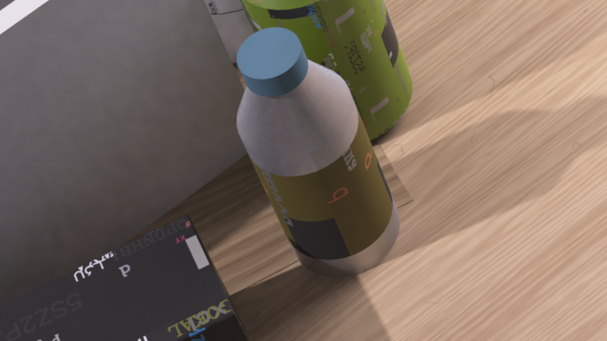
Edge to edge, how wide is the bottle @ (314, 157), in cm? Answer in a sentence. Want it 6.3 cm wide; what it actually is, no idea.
The bottle @ (314, 157) measures 5.4 cm across.
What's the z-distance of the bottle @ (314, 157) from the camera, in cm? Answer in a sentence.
The depth of the bottle @ (314, 157) is 111.4 cm.
